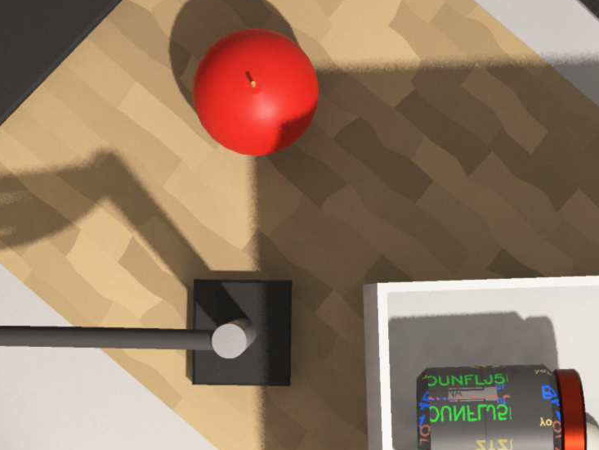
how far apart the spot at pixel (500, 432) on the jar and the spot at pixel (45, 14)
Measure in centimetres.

38.9

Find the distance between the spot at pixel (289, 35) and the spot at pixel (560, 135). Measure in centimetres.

18.4

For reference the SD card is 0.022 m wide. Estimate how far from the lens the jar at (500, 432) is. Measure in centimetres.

97.5

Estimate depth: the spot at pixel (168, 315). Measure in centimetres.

108.5

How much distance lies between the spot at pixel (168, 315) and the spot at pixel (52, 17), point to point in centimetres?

20.2

